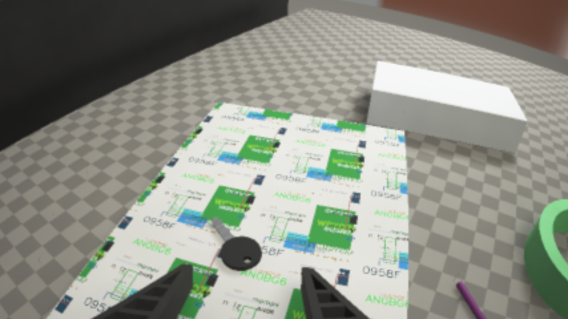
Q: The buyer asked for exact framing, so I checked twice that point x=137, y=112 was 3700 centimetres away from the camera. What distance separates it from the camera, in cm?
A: Roughly 34 centimetres. The 3700 centimetres figure must have the wrong number or unit.
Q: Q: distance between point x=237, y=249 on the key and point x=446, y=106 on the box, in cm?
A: I get 22.5 centimetres.
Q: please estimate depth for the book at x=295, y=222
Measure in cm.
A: 20.4 centimetres.
